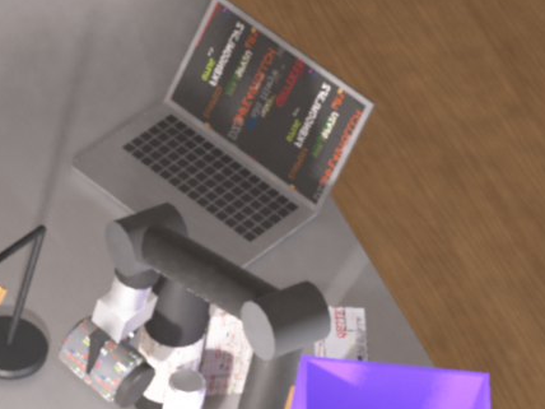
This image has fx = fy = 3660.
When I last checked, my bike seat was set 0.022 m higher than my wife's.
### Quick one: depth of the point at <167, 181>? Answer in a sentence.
The camera is separated from the point at <167, 181> by 5.51 m.

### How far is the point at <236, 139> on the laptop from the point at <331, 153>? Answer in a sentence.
Taking depth into account, the point at <236, 139> on the laptop and the point at <331, 153> are 0.17 m apart.

